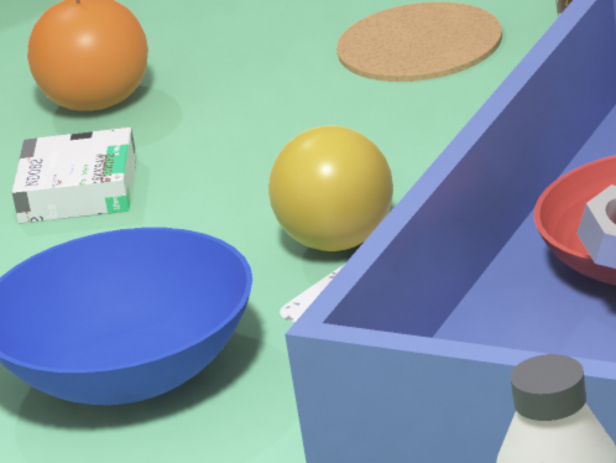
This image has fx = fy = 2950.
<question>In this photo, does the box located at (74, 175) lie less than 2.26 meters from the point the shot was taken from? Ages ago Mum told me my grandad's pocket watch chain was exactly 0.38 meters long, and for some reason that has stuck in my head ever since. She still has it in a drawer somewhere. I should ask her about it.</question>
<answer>Yep</answer>
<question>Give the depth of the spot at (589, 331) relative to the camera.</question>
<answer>1.47 meters</answer>
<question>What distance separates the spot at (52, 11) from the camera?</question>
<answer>1.75 meters</answer>
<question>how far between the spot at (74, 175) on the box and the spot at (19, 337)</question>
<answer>0.17 meters</answer>
